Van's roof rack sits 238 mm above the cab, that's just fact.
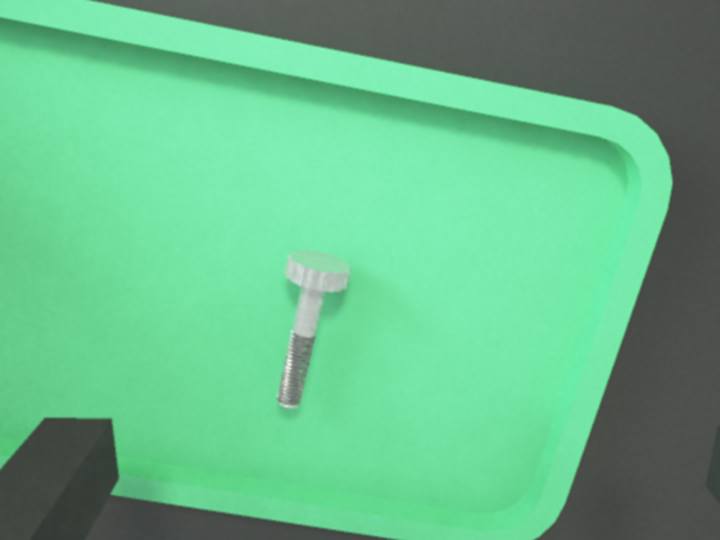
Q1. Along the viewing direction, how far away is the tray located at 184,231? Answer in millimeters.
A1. 148

